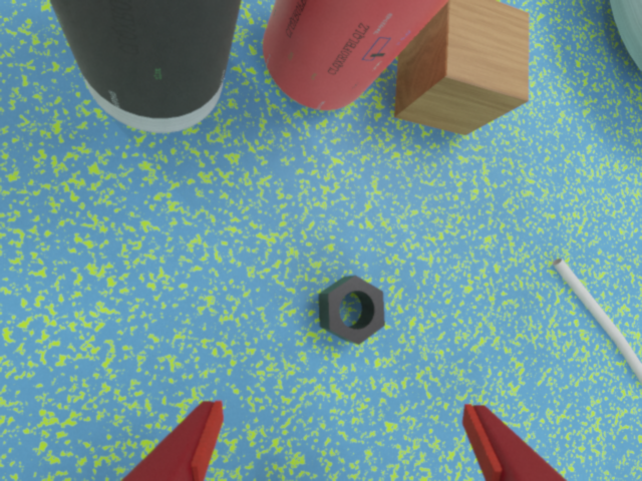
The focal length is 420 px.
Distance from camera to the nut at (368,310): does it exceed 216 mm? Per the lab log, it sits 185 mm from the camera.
Nope.
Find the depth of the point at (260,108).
188 mm.
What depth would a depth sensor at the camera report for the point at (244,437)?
169 mm.
